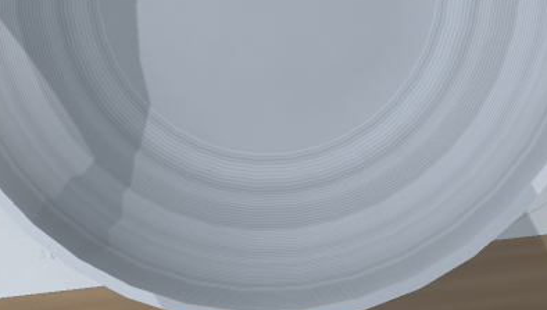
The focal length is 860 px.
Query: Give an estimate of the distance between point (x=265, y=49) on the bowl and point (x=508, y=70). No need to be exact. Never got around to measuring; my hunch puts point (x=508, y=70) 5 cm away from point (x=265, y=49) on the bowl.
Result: 6 cm
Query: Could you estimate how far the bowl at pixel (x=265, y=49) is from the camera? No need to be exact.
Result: 23 cm
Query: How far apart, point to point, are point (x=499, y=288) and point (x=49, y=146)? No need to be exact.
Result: 13 cm
